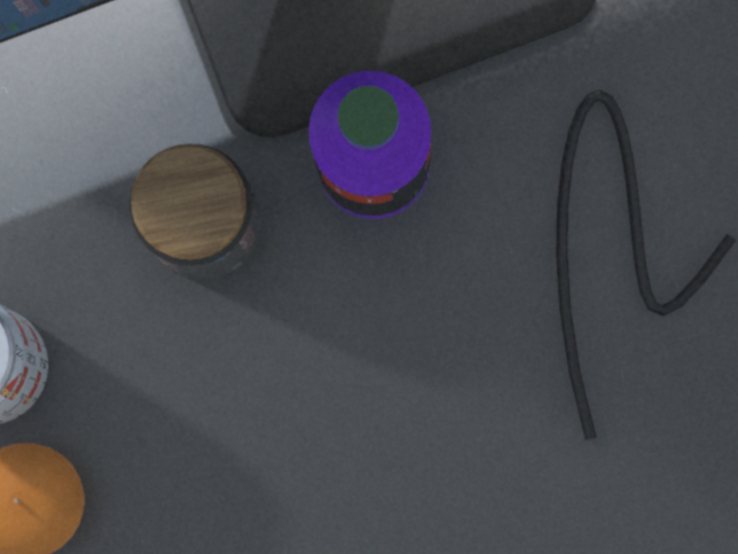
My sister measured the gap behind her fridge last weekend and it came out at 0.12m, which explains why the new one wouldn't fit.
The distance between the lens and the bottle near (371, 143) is 1.39m.
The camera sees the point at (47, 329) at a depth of 1.57m.
